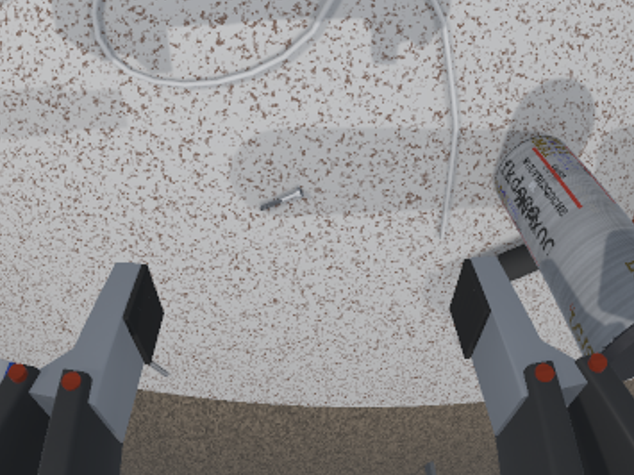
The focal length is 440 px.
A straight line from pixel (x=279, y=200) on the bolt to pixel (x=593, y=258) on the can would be 16 centimeters long.
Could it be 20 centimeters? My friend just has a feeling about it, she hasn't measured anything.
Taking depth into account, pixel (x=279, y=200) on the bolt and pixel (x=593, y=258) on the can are 16 centimeters apart.
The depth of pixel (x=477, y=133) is 22 centimeters.
